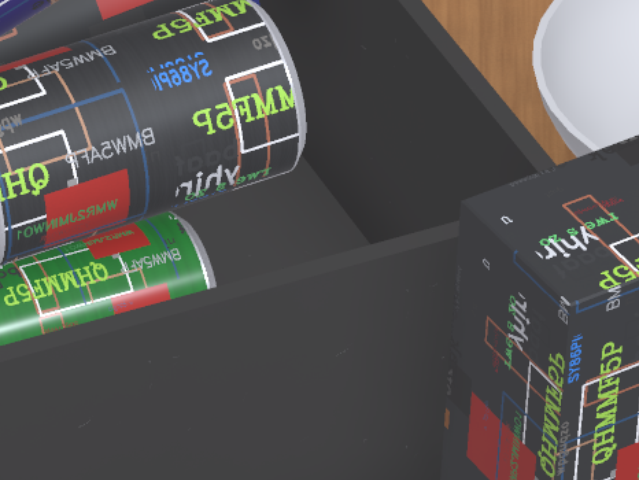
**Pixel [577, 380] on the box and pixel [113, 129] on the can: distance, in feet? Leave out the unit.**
0.7

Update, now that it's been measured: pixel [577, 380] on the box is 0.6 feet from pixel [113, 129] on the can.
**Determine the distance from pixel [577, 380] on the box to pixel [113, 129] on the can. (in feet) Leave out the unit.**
0.6

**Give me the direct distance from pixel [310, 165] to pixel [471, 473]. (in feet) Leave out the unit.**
0.7

